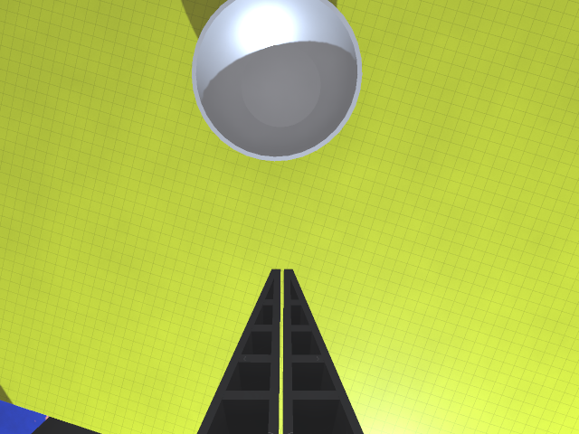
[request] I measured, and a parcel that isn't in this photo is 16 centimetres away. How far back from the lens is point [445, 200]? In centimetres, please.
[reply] approximately 29.6 centimetres
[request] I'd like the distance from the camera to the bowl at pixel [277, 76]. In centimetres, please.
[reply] approximately 28.9 centimetres
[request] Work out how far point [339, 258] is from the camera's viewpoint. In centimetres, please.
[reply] approximately 30.7 centimetres
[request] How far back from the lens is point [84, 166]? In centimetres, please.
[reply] approximately 31.2 centimetres
